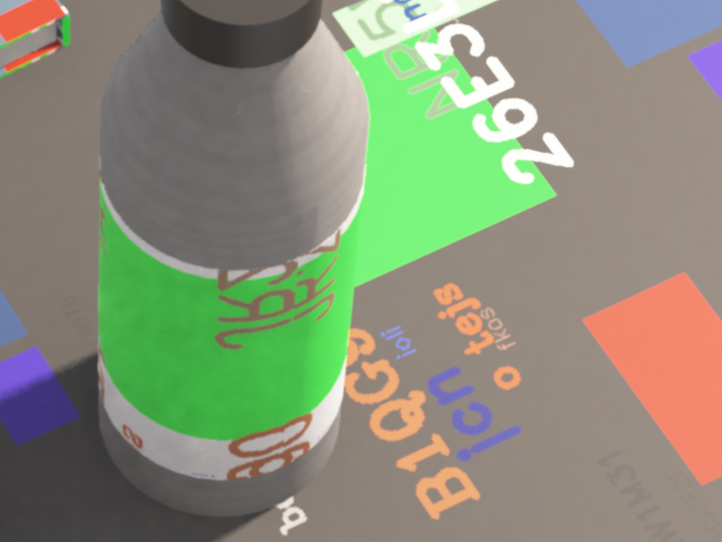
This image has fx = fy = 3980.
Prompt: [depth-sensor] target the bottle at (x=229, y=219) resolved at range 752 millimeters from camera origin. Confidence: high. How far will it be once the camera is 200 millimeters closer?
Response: That would be 552 millimeters.

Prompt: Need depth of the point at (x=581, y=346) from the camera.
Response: 871 millimeters.

